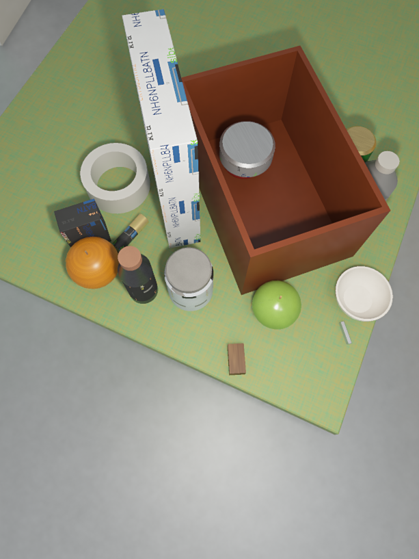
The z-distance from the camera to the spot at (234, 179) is 0.813 m.
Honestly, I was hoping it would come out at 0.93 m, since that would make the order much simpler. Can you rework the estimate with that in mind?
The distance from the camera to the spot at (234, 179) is 0.813 m.
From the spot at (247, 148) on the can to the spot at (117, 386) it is 1.071 m.
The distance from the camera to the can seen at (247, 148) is 0.695 m.
